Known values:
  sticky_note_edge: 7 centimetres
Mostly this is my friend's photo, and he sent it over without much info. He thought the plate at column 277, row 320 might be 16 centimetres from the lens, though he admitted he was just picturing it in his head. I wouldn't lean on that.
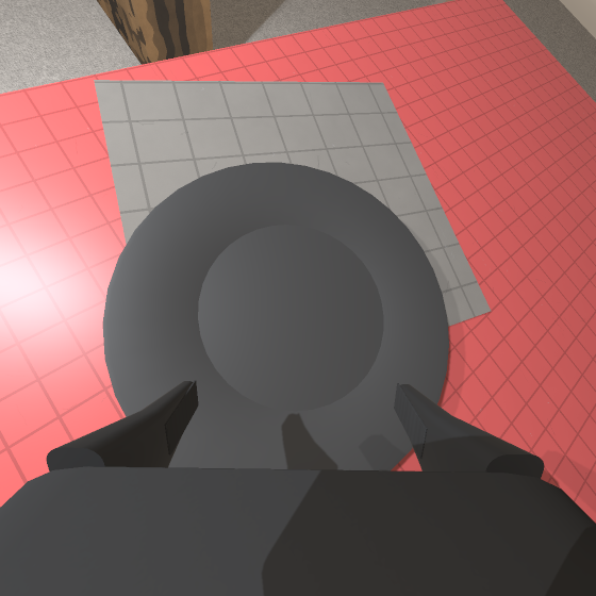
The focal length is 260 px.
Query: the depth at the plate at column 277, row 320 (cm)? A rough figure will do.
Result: 20 centimetres.
